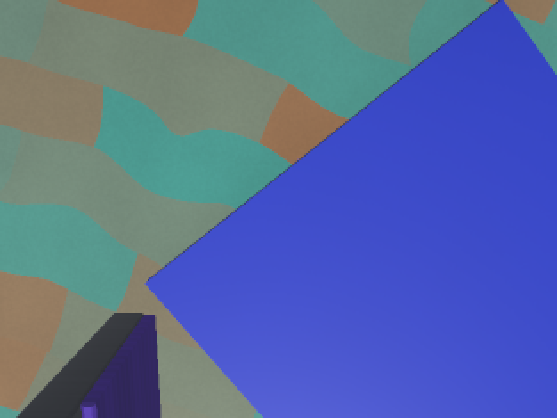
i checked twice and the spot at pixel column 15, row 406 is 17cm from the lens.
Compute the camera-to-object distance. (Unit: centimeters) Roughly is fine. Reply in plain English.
17cm.
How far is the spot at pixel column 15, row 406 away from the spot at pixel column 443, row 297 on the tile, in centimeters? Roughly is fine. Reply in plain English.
I get 10cm.
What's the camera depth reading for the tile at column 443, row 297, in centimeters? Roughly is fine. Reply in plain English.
It's 15cm away.
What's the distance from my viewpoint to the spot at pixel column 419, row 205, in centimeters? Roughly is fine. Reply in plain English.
It's 15cm away.
